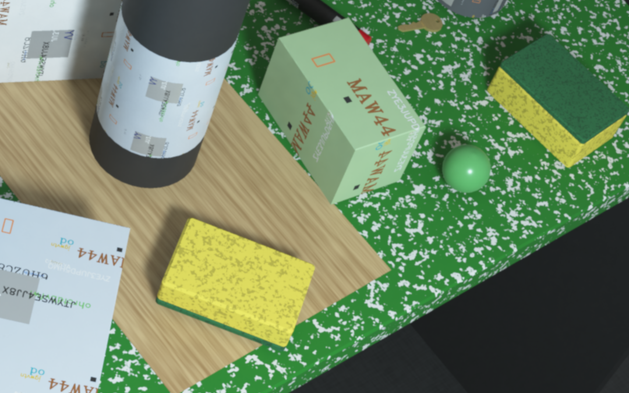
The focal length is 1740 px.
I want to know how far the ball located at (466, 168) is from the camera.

1.41m.

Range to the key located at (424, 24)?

1.54m.

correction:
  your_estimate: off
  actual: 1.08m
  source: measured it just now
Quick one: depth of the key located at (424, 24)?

1.08m.

